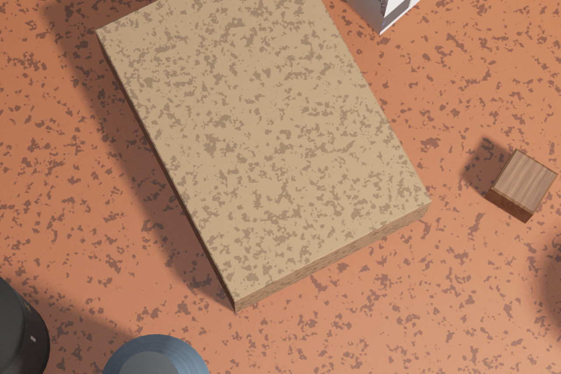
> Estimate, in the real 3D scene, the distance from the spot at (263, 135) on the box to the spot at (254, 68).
4.2 cm
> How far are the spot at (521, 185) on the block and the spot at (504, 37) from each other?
10.9 cm
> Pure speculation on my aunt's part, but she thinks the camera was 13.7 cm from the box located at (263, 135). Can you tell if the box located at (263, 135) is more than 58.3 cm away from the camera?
yep
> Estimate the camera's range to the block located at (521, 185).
89.3 cm
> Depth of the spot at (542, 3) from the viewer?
95.1 cm
